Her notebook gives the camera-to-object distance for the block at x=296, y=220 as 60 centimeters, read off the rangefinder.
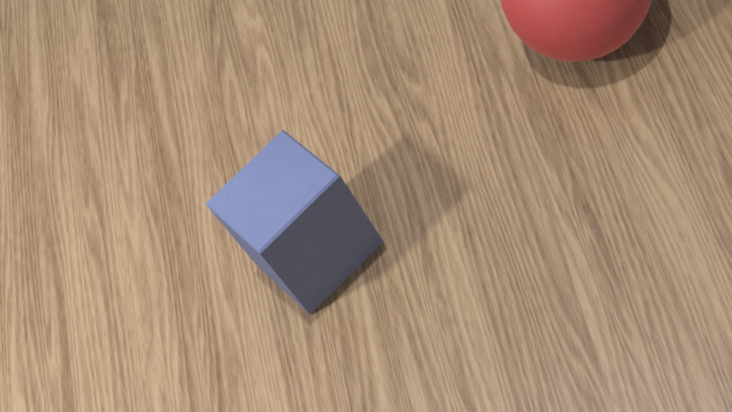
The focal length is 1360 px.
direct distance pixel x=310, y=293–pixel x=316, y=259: 2 centimeters.
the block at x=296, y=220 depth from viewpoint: 60 centimeters.
